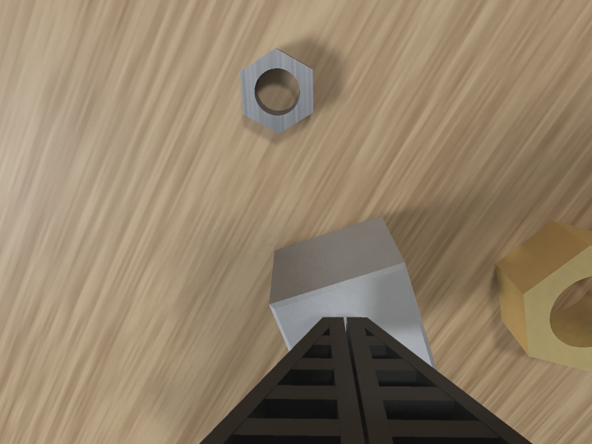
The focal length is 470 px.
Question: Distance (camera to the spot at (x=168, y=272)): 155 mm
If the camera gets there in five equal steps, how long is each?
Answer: 31 mm

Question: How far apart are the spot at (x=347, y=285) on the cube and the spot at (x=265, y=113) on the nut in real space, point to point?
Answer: approximately 51 mm

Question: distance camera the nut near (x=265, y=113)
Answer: approximately 127 mm

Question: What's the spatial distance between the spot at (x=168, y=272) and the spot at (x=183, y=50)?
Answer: approximately 70 mm

